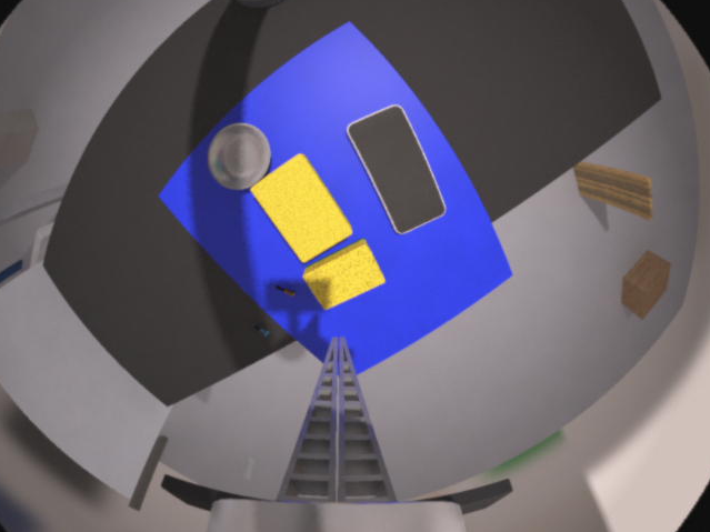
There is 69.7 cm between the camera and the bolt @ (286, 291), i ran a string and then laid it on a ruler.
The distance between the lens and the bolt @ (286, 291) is 69.7 cm.
